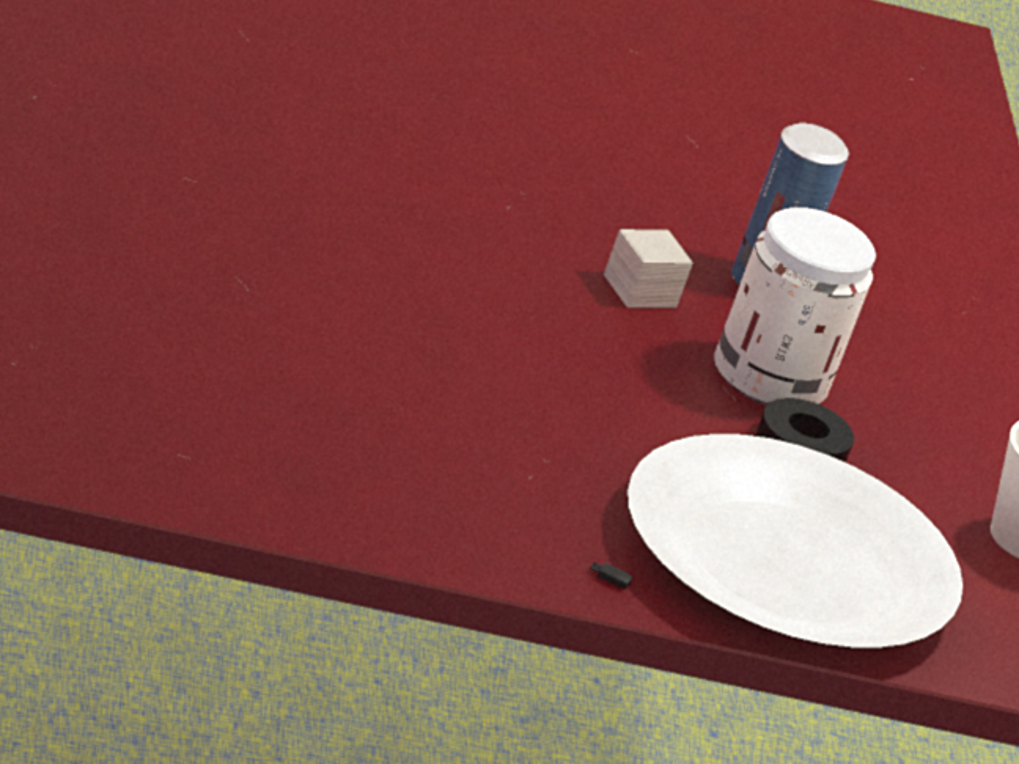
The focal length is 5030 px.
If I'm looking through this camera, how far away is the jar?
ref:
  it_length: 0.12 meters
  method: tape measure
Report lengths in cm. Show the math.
Physical size = 12.0 cm (given)
Endpoints: (760, 403), (831, 214)
Apparent size = √((831 − 760)² + (403 − 214)²) = 202 px
Distance = focal length × physical size ÷ apparent size = 5030 × 12.0 ÷ 202 = 298.8 cm
